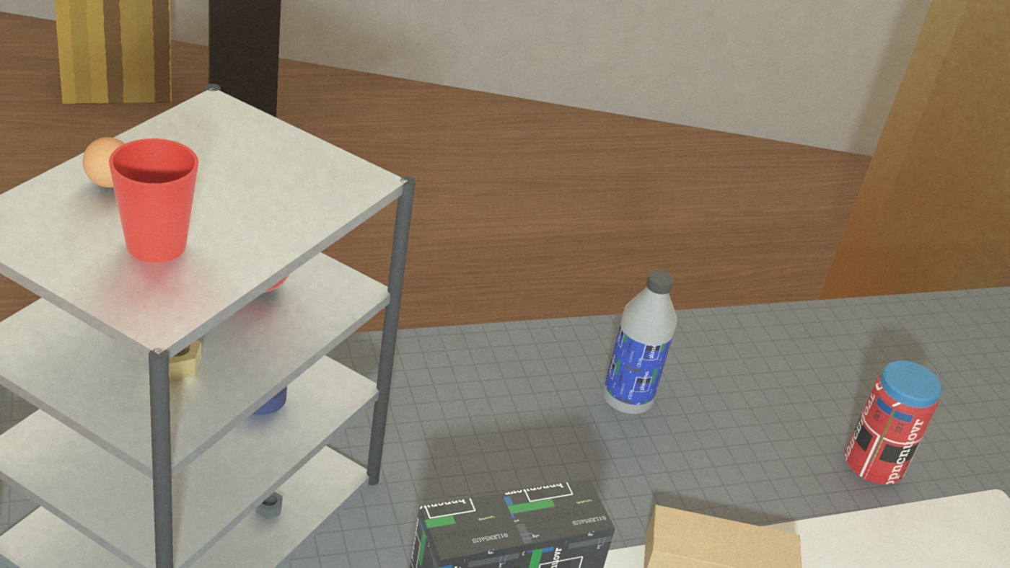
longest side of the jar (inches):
6
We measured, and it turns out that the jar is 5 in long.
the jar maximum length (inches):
5
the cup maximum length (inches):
3
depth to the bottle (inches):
48
